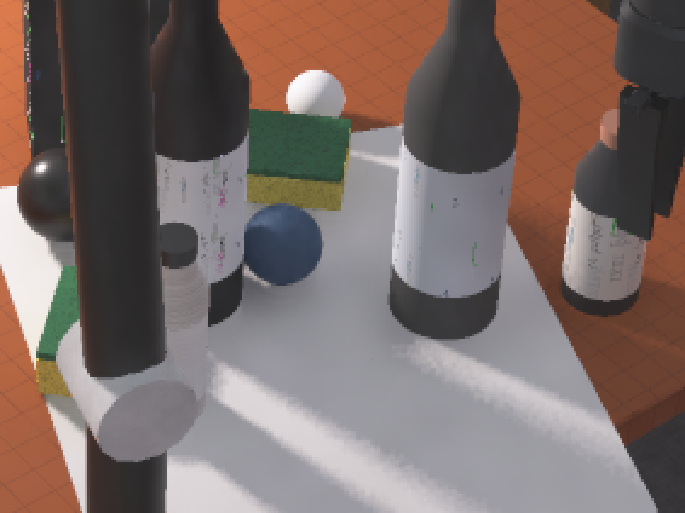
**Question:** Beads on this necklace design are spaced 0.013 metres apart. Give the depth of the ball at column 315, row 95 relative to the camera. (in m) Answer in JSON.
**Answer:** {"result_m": 2.16}

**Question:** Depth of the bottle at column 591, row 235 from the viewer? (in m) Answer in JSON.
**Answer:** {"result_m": 2.01}

